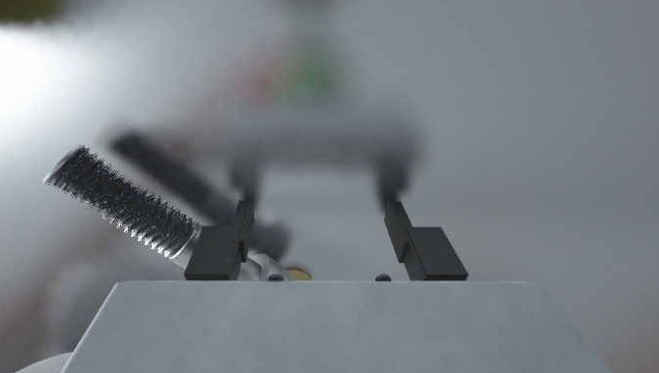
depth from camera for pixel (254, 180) The camera is 0.137 meters from pixel (254, 180).
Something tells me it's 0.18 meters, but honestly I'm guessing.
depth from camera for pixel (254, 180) Pixel (254, 180) sits about 0.137 meters away.
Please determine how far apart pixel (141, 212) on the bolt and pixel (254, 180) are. approx 0.047 meters
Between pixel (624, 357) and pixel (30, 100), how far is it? I get 0.382 meters.
